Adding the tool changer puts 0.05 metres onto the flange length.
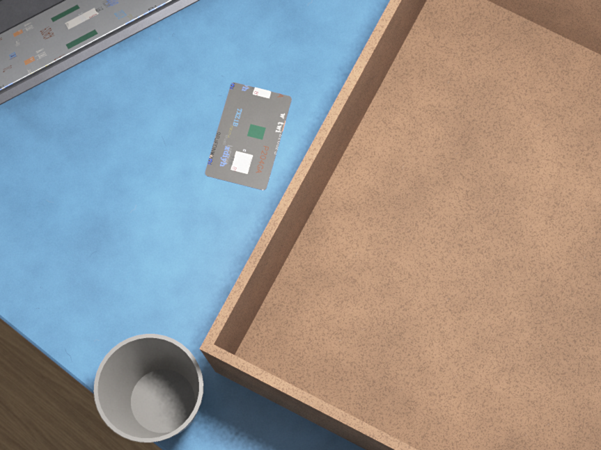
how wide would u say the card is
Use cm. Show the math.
Distance ≈ 126.1 cm
Edge pixels: (218, 127), (278, 144)
Size in the image = √((278 − 218)² + (144 − 127)²) = 62 px
Focal length ≈ 1490 px
Actual size = distance × size in the image ÷ focal length = 126.1 × 62 ÷ 1490 = 5.2 cm
